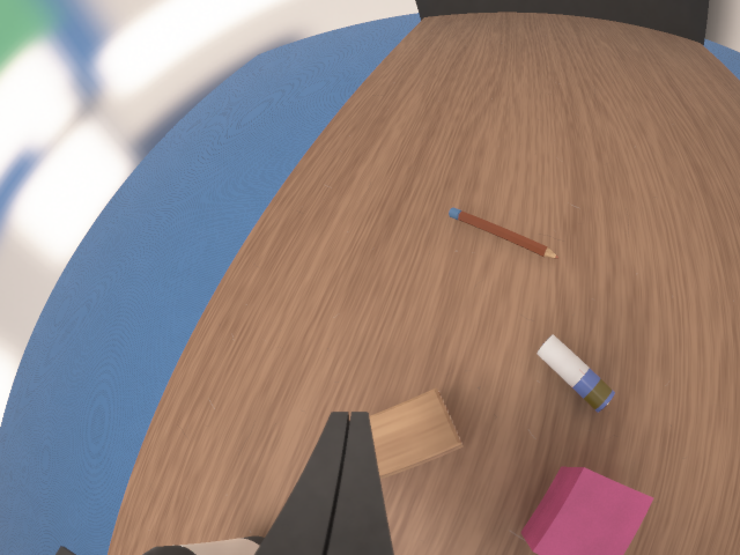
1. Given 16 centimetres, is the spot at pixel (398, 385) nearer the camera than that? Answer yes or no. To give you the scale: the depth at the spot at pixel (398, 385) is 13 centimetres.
yes
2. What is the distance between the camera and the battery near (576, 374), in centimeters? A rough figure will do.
10
